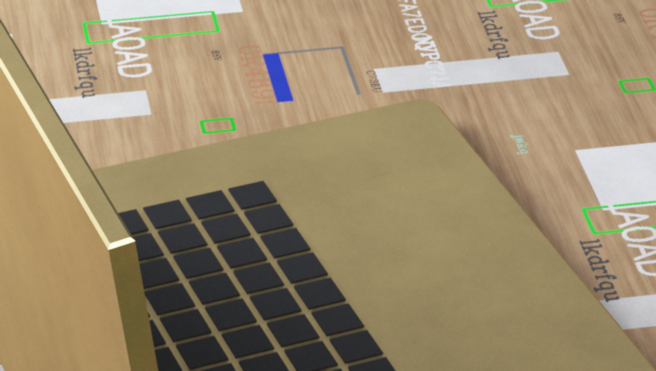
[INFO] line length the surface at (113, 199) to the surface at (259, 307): 10.1cm.
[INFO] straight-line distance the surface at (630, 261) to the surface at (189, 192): 18.7cm.
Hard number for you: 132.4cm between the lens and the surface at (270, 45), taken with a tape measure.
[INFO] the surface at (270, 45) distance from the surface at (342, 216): 16.8cm.
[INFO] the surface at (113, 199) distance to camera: 119.2cm.
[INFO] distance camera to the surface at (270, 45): 132.4cm.
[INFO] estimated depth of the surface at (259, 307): 112.5cm.
